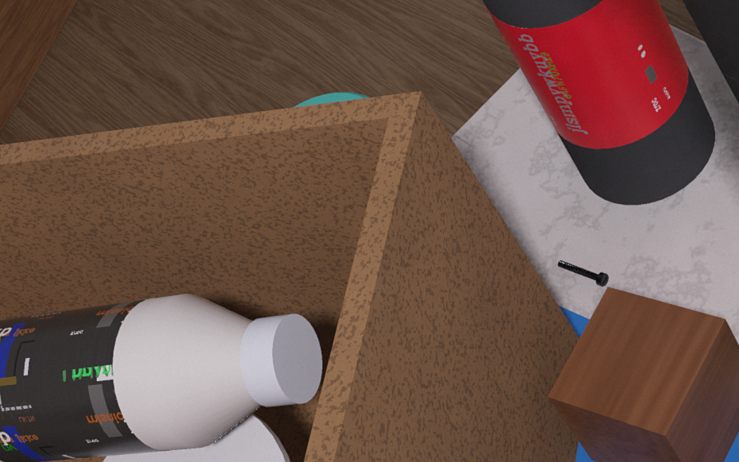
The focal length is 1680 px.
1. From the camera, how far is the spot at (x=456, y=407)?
Roughly 551 millimetres
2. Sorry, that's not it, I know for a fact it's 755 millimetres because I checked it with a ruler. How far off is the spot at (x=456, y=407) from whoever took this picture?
755 millimetres
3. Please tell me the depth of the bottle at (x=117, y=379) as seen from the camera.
Roughly 777 millimetres
